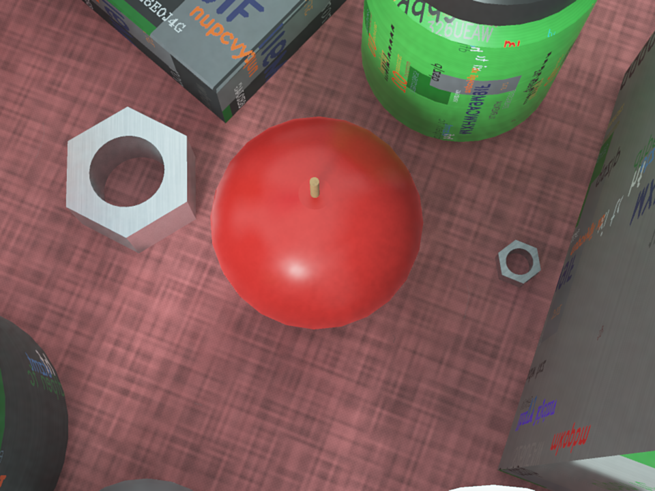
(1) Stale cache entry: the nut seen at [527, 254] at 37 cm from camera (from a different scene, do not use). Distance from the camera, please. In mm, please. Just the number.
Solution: 309
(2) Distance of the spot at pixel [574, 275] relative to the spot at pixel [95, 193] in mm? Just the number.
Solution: 151
